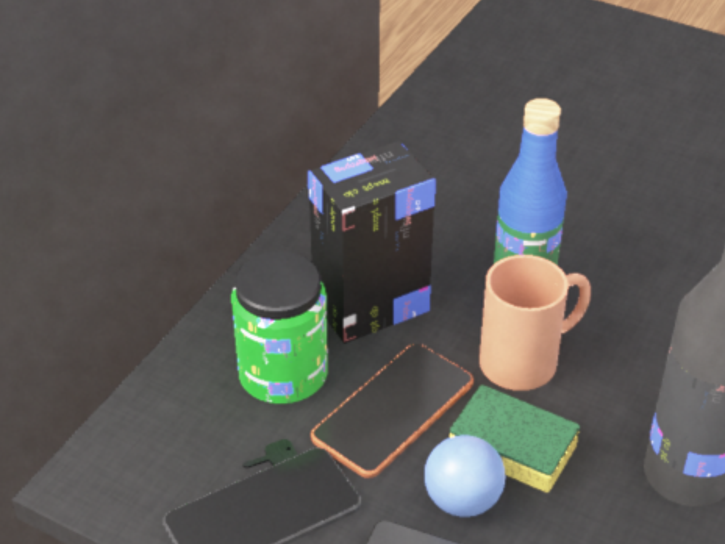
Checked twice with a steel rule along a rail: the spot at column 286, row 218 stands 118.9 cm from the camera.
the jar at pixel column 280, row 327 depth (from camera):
96.5 cm.
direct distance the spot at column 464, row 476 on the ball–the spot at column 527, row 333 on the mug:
13.6 cm.
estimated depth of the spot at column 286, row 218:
118.9 cm.
